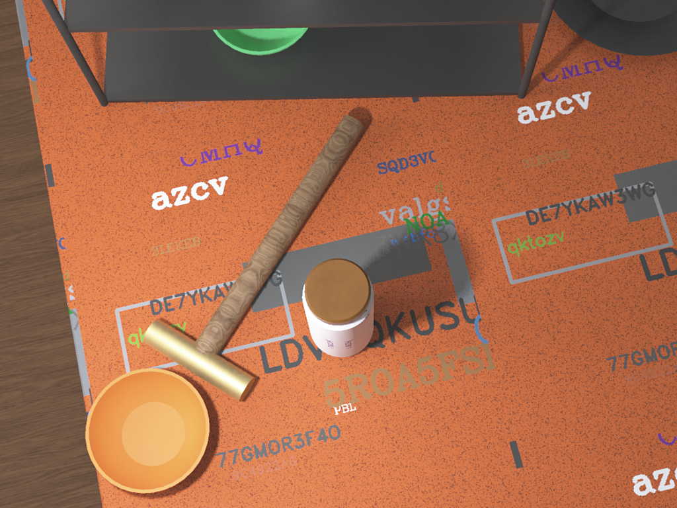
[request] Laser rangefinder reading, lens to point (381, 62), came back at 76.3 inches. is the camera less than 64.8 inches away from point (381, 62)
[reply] No
